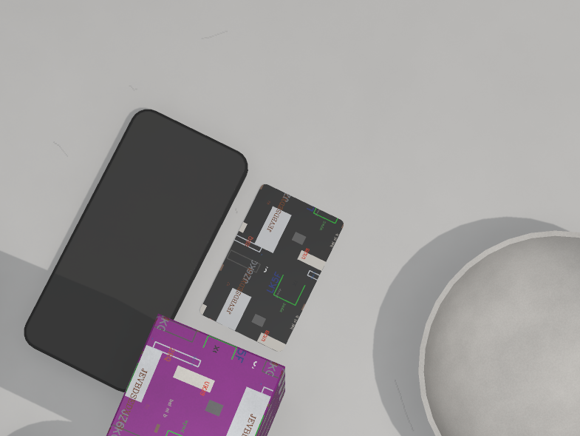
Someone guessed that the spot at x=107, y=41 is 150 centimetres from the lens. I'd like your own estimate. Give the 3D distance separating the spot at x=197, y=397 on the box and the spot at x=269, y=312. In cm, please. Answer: 20.1 centimetres
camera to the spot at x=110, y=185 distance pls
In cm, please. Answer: 112.4 centimetres
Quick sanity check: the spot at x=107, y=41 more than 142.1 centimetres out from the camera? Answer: No
